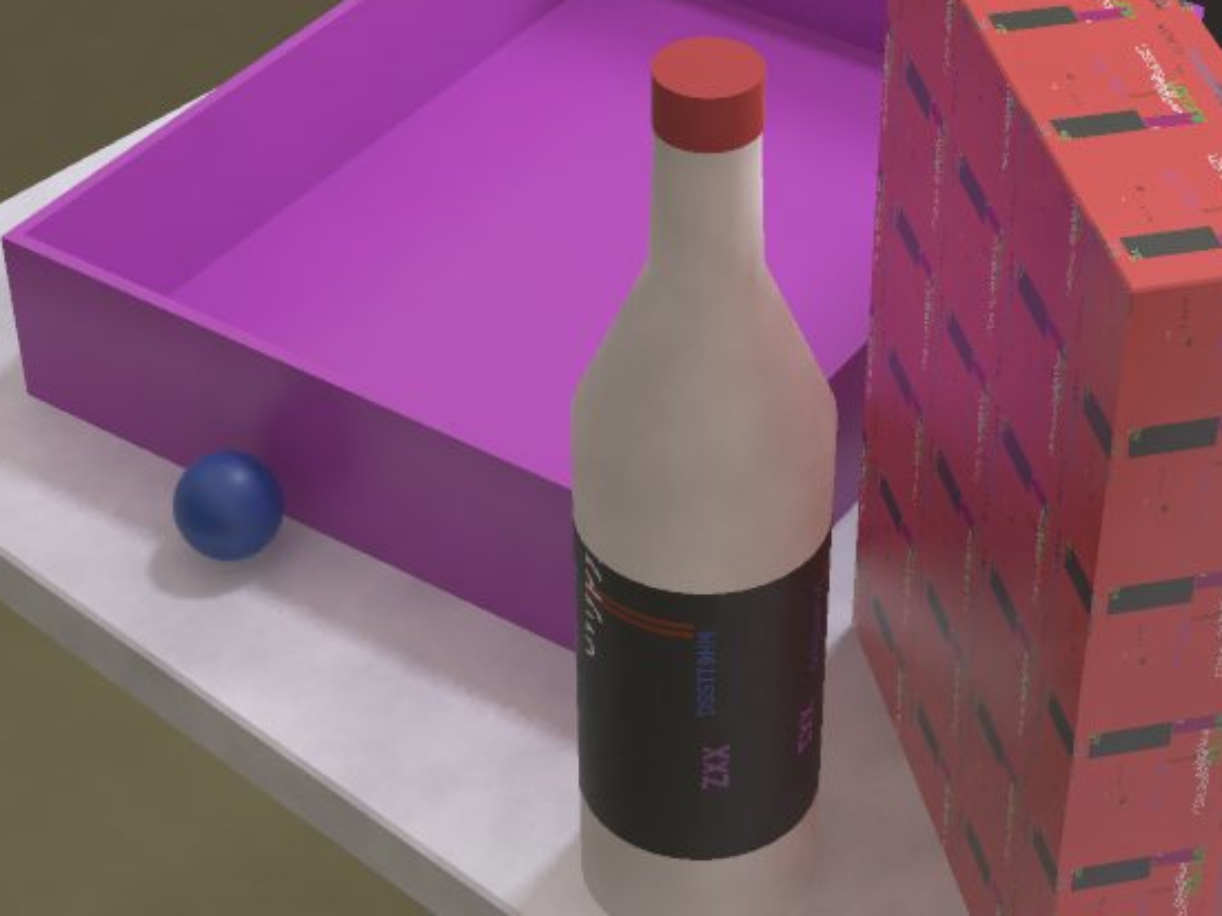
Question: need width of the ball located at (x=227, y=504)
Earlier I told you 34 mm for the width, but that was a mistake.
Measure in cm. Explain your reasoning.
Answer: Distance from the camera ~ 104.5 cm
Opposite edges: (174, 505), (282, 505)
Span in the image = 282 - 174 = 108 px
Focal length ~ 2940 px
Actual span = distance from the camera * span in the image / focal length = 104.5 * 108 / 2940 = 3.8 cm
